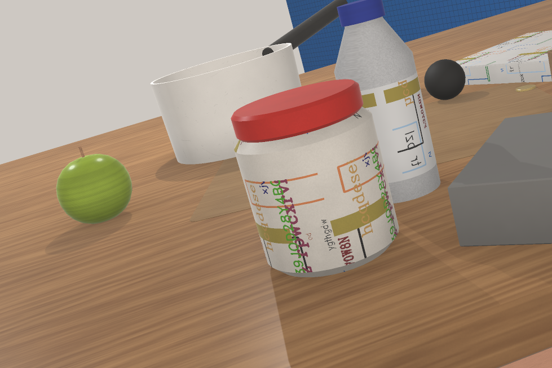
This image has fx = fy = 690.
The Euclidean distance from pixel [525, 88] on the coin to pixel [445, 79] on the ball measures 8 cm.
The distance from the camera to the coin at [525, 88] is 67.9 cm.
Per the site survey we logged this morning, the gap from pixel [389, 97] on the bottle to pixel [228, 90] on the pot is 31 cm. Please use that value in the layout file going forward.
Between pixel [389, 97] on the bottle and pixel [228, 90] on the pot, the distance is 31 cm.
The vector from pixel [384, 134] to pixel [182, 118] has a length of 34.7 cm.
